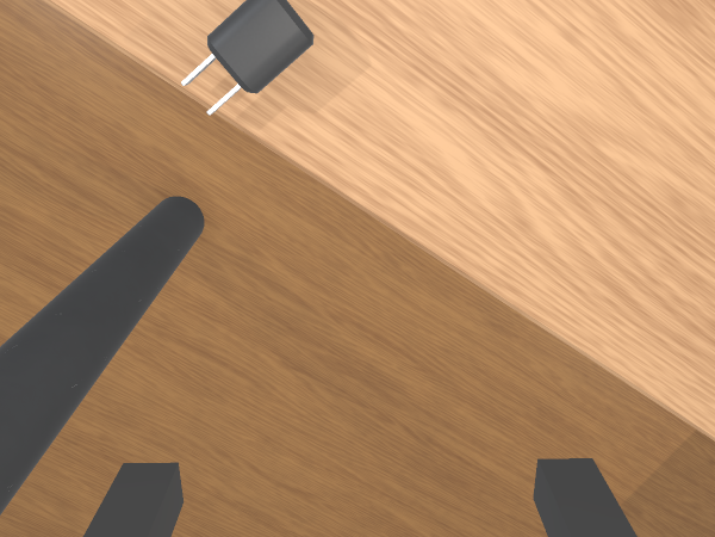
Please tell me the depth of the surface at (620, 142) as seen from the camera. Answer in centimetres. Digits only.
23.1
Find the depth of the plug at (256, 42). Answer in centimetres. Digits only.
19.6
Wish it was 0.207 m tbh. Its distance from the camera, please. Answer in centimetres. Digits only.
19.6
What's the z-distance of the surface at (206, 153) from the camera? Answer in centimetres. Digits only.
104.1
